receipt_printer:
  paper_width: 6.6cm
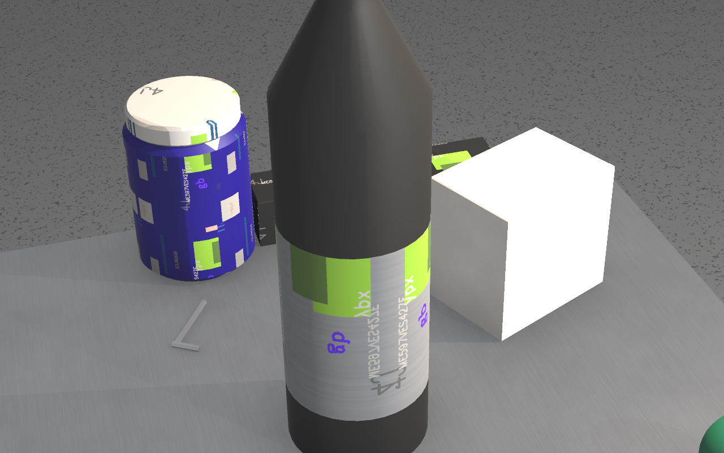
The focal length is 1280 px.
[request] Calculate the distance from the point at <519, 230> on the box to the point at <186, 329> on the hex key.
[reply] 23.9cm
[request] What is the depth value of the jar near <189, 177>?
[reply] 87.9cm
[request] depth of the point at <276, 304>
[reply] 90.9cm
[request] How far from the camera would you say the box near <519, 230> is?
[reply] 82.8cm
